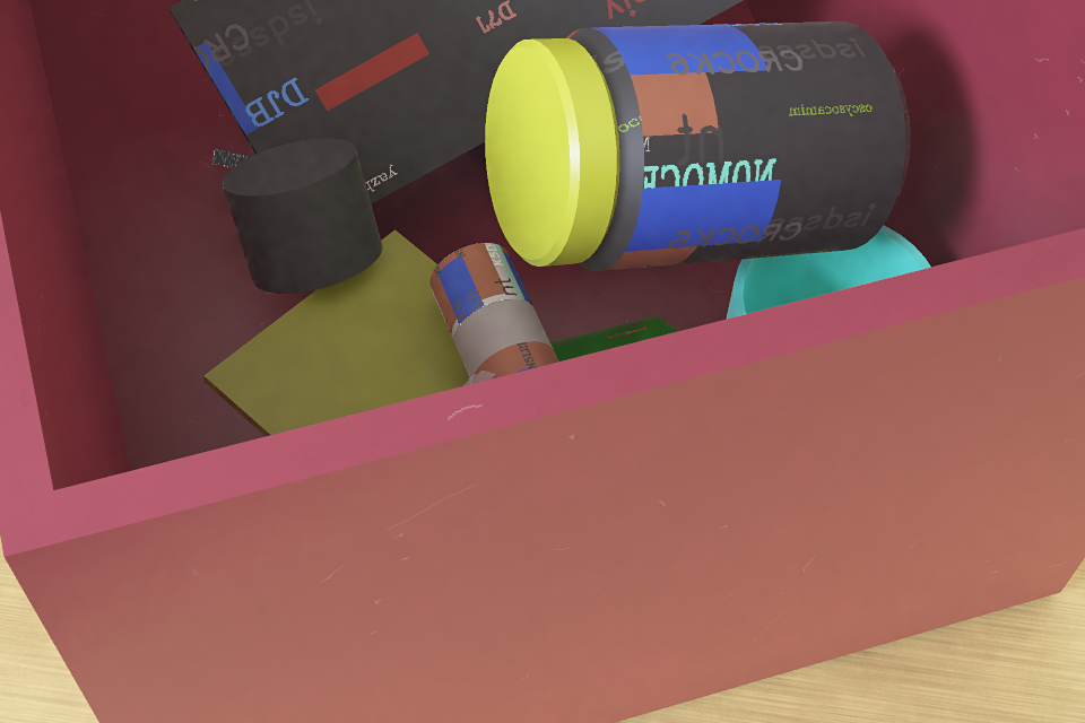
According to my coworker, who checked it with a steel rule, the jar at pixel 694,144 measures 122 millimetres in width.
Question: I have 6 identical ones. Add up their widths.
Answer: 732 millimetres

